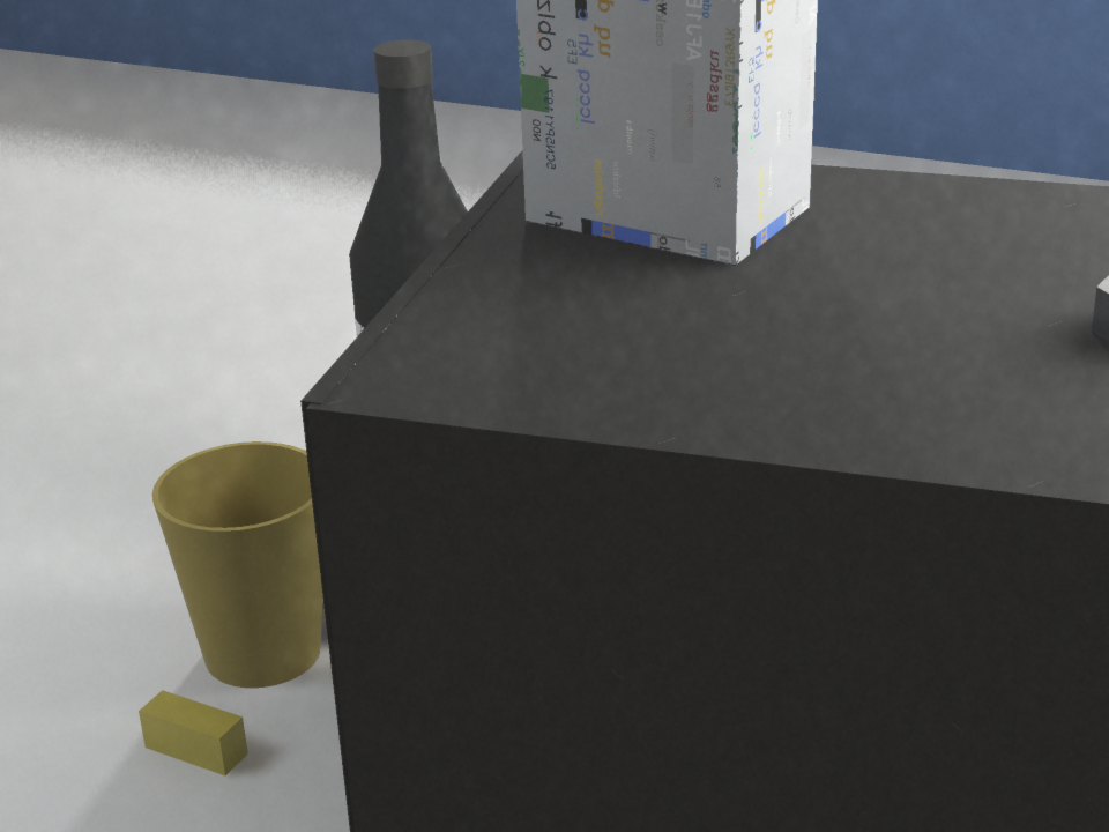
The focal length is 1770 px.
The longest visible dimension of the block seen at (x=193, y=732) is 0.057 meters.
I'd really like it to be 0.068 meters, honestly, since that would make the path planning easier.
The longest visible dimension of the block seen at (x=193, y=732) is 0.057 meters.
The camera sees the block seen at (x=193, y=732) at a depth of 0.879 meters.
